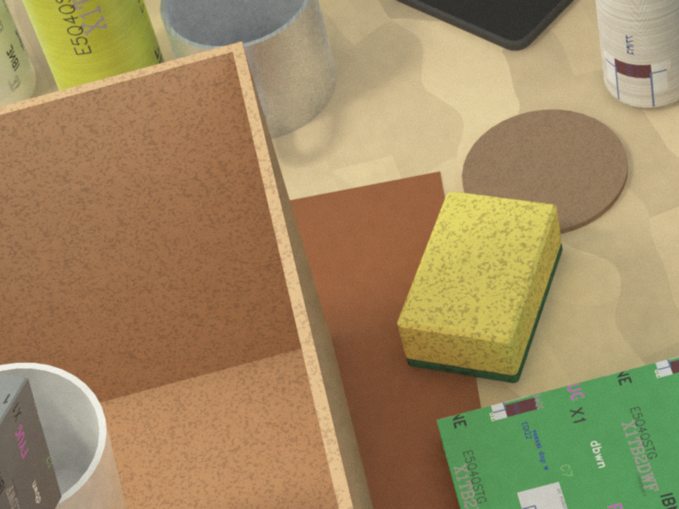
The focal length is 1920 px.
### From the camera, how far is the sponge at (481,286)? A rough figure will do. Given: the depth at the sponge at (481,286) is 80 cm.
80 cm

